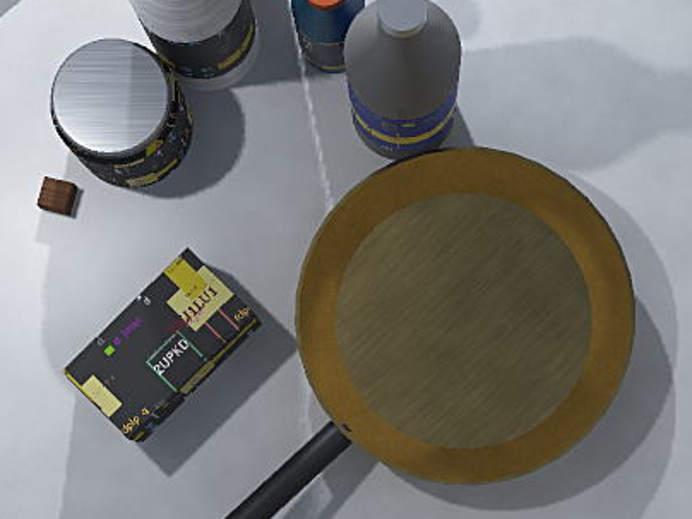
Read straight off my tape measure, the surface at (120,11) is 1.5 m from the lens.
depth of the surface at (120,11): 1.5 m
